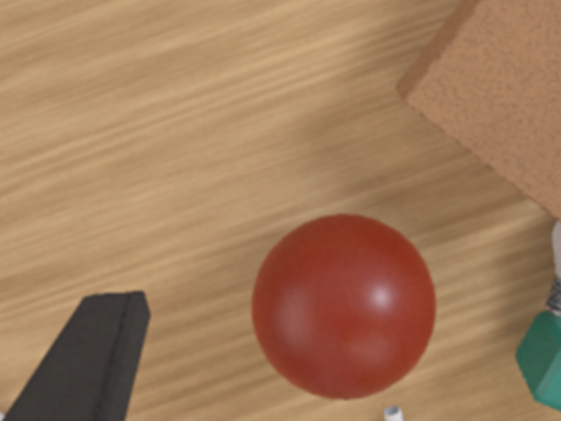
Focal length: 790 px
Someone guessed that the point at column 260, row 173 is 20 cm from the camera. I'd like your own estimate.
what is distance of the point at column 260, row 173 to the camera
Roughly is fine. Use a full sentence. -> Relative to the camera, the point at column 260, row 173 sits at a depth of 26 cm.
